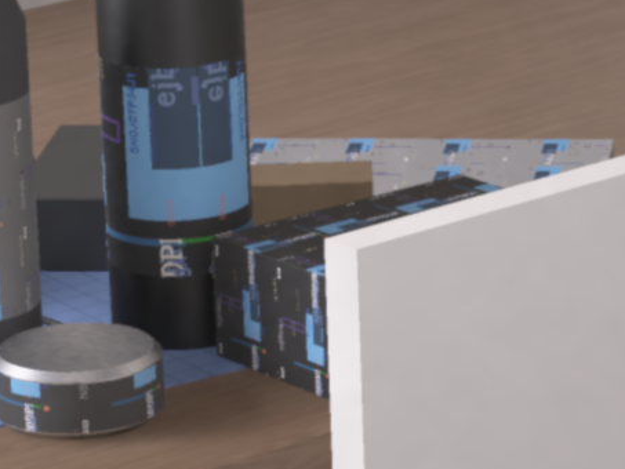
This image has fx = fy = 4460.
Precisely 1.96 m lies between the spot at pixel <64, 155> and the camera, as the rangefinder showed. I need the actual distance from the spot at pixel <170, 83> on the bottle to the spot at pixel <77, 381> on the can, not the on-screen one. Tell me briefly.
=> Straight line: 0.14 m.
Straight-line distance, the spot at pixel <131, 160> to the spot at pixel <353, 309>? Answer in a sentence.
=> It comes to 0.39 m.
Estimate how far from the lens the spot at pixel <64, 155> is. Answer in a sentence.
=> The depth is 1.96 m.
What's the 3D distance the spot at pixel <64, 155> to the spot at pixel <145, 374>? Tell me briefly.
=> 0.27 m
